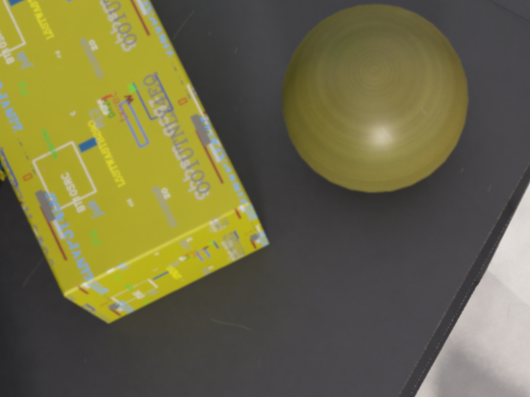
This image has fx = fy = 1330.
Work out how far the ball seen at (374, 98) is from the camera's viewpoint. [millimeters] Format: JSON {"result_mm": 440}
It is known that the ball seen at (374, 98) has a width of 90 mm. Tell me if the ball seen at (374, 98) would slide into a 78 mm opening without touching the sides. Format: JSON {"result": false}
